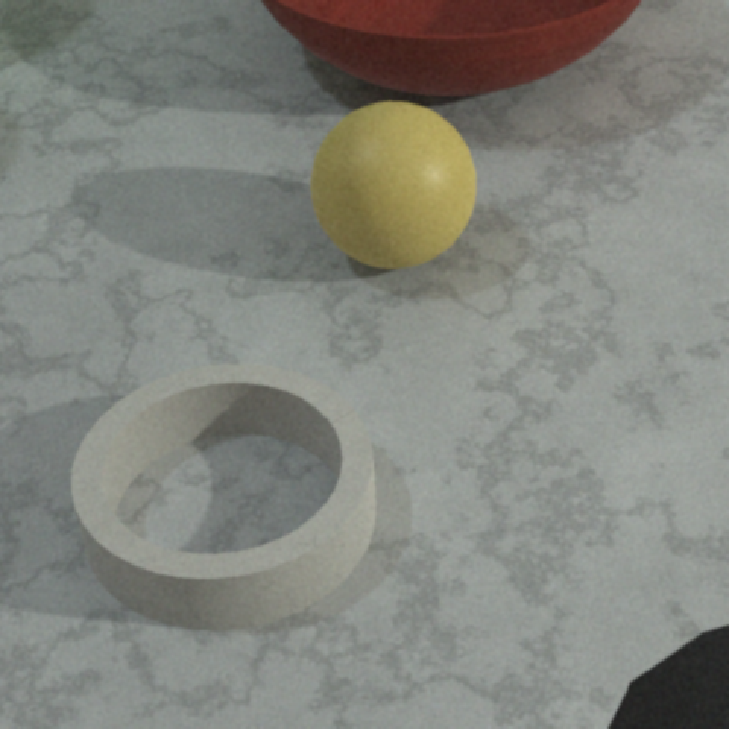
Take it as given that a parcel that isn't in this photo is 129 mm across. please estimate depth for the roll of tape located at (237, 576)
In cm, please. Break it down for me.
Physical size ≈ 9.2 cm
Edge pixels: (80, 526), (372, 467)
Size in the image = √((372 - 80)² + (526 - 467)²) = 298 px
Focal length ≈ 1630 px
Depth = focal length · physical size / size in the image = 1630 · 9.2 / 298 = 50.3 cm
